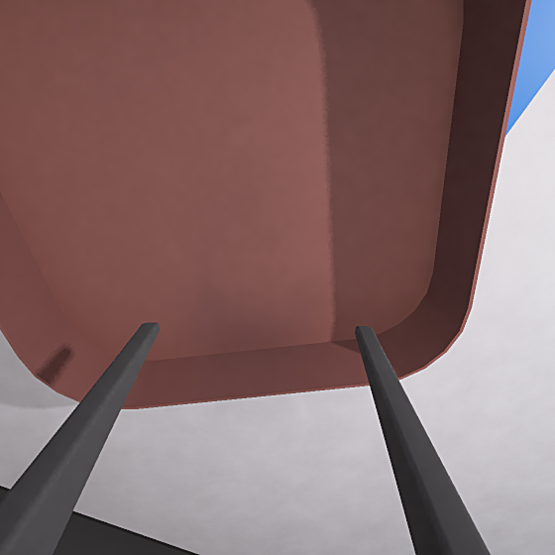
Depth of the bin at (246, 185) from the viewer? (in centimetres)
23.2 cm
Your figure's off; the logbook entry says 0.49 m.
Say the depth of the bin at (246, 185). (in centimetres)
49 cm
